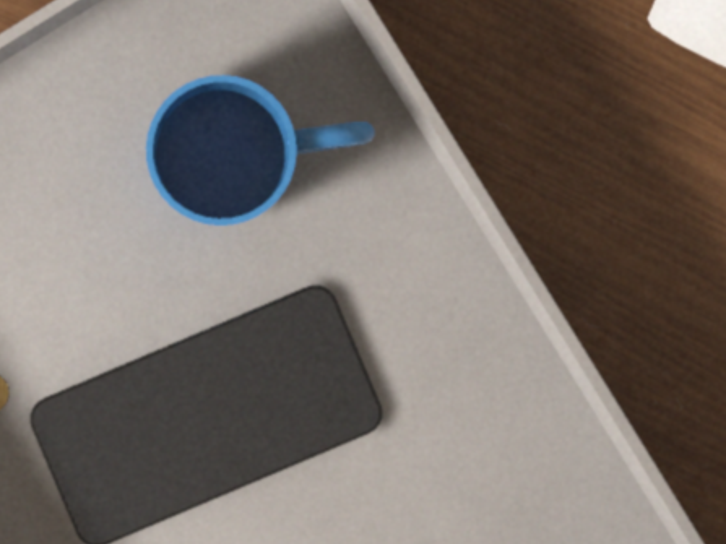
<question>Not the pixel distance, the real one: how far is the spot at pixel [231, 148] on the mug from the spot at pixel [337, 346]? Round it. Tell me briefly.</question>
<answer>10 cm</answer>
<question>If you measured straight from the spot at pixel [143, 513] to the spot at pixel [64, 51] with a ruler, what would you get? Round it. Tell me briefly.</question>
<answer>Estimated: 22 cm.</answer>
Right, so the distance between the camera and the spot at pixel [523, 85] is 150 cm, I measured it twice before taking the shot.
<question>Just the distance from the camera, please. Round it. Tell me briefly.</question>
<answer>150 cm, as you mentioned.</answer>
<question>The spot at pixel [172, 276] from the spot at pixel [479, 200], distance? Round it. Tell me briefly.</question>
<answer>Straight line: 16 cm.</answer>
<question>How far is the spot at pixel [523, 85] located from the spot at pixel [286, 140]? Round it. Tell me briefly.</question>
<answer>Straight line: 13 cm.</answer>
